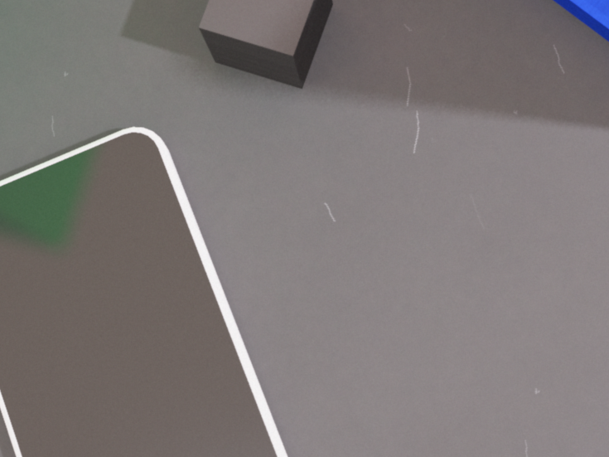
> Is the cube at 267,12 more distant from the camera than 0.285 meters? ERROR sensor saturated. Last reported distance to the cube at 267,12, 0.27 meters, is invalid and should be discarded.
yep
